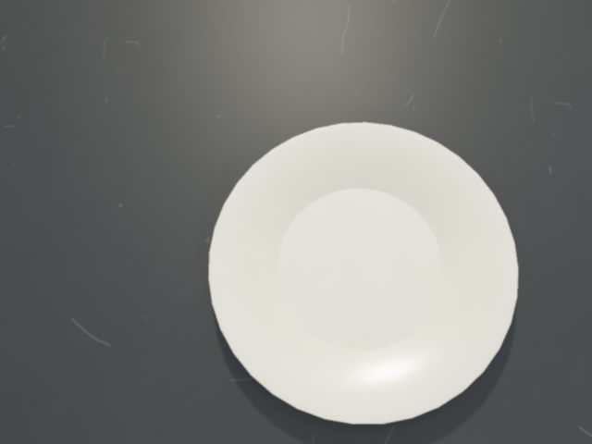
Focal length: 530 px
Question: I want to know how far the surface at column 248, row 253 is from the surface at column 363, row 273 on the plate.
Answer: 5.9 cm

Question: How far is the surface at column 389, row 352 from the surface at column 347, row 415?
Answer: 3.7 cm

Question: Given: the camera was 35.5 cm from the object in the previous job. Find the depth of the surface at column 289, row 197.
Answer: 28 cm

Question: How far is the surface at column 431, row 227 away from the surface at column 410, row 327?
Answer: 5.3 cm

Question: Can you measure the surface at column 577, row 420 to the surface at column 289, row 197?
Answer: 17.3 cm

